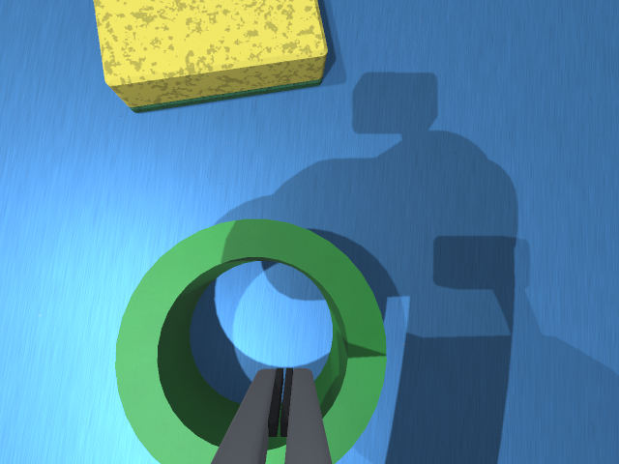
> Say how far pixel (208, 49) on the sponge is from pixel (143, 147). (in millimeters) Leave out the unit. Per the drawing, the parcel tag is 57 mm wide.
65
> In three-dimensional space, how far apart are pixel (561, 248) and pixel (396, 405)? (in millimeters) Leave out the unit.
131
